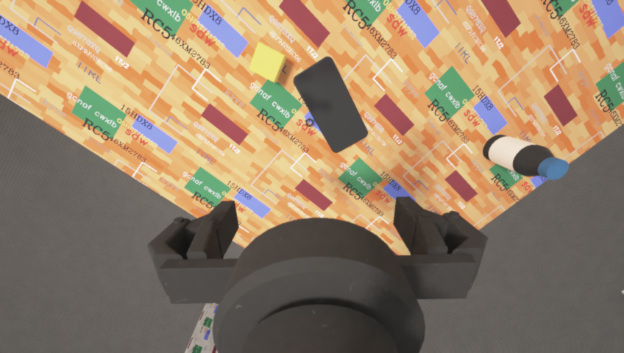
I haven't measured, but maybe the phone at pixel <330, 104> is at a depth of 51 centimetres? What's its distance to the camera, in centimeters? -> About 38.1 centimetres.
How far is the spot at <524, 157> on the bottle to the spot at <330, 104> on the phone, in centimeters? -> About 30.2 centimetres.
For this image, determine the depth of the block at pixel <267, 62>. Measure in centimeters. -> About 32.7 centimetres.
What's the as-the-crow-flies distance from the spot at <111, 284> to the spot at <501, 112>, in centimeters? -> About 220.5 centimetres.
